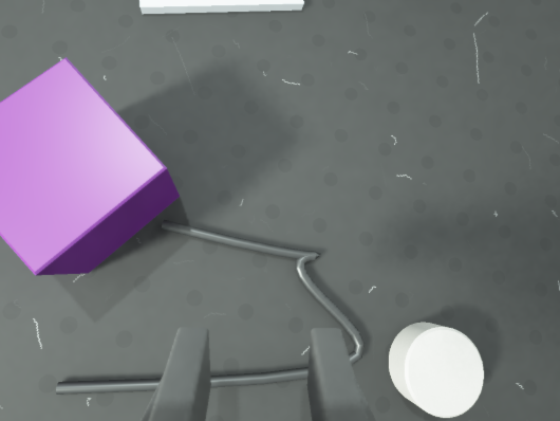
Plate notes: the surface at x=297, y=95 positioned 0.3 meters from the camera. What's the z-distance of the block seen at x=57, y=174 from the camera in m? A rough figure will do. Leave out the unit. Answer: 0.18
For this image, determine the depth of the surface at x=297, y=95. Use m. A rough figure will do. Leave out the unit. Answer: 0.3
